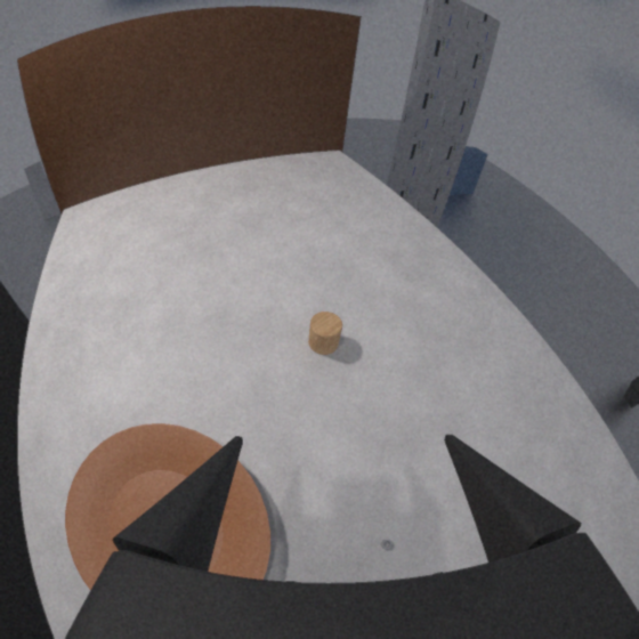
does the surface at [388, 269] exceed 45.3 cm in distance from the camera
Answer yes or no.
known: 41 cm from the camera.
no
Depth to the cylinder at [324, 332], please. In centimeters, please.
29.3
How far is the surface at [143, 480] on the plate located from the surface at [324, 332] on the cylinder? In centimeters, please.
21.4
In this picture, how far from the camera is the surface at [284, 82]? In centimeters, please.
50.5
